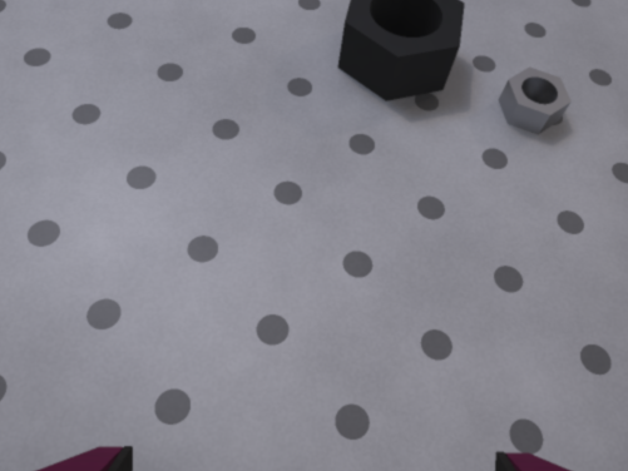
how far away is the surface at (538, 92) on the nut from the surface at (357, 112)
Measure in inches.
It comes to 2 in.
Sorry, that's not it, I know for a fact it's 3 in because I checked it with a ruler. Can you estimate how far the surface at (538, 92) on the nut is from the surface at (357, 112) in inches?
Based on your figure, 3 in.
